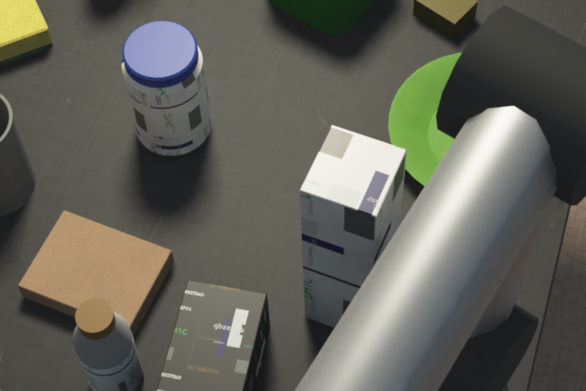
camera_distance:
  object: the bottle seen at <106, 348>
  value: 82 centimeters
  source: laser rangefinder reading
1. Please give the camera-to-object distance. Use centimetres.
The bottle seen at <106, 348> is at a depth of 82 centimeters.
